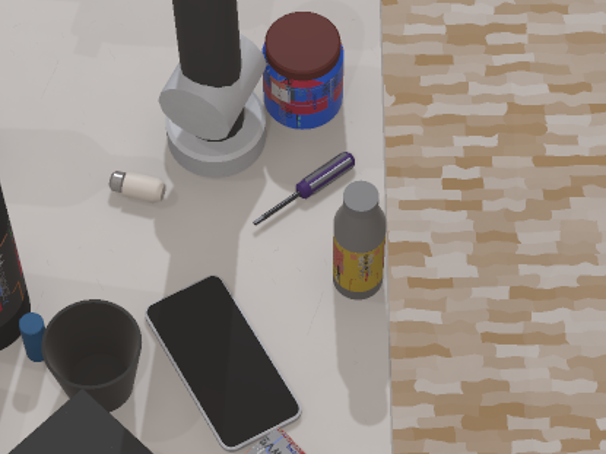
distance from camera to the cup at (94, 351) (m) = 1.81
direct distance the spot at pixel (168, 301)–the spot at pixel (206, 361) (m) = 0.07
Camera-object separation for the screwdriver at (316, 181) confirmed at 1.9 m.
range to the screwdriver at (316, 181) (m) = 1.9
